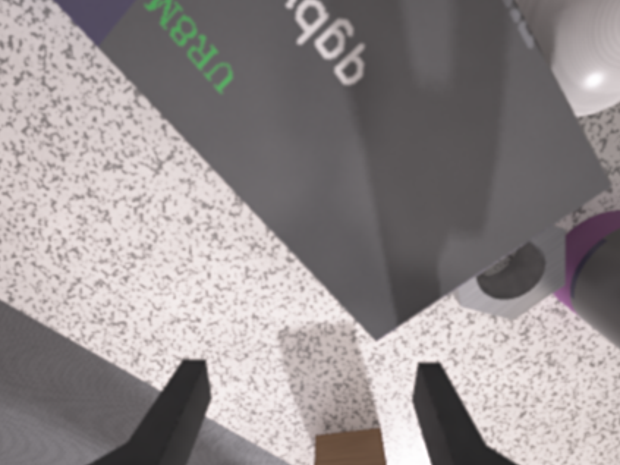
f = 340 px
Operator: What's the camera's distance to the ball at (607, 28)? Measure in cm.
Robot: The depth is 7.7cm.
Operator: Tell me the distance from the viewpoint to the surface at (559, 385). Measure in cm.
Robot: I'd estimate 15.8cm.
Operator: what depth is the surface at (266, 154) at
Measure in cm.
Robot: Maybe 7.4cm.
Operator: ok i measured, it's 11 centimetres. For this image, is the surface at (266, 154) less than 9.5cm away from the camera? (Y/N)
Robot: N.
